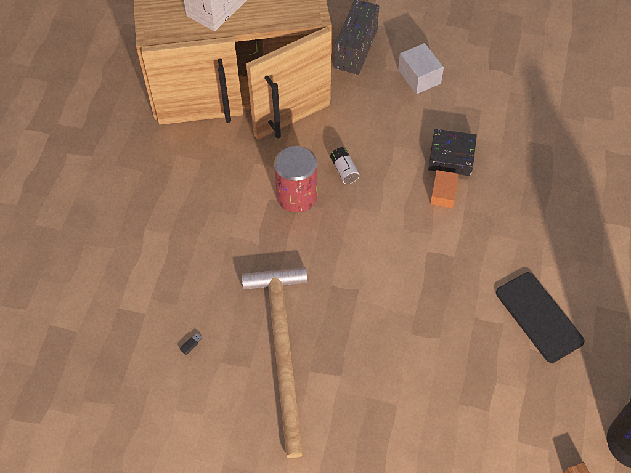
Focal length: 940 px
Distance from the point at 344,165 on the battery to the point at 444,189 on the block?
0.18 m

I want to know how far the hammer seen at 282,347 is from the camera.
1.52 m

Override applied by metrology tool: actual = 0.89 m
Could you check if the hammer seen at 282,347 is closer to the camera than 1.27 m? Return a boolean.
True

